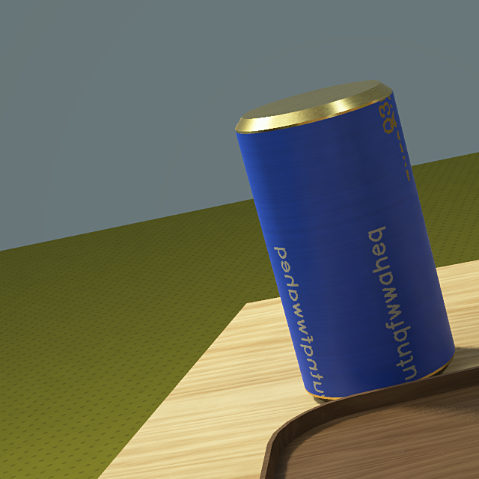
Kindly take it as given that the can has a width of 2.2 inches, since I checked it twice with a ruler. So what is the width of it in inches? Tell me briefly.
2.2 inches, as you mentioned.
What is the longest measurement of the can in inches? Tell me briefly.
4.3 inches.
